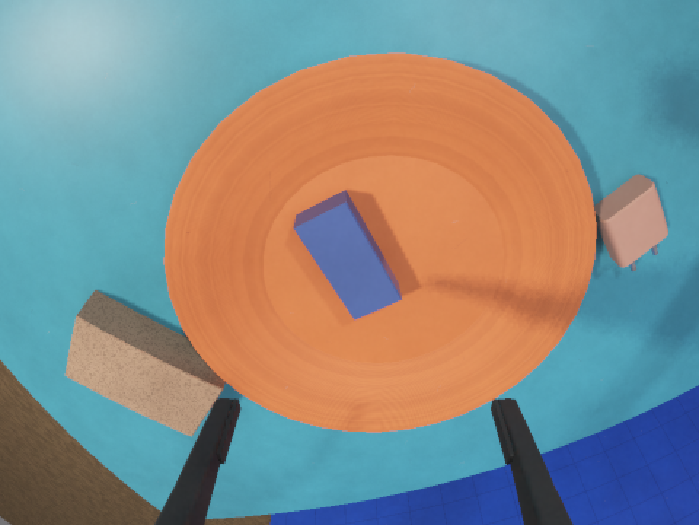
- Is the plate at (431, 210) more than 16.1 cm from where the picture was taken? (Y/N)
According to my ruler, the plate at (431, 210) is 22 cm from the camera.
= Y
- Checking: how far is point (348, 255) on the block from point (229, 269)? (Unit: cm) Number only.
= 6.8
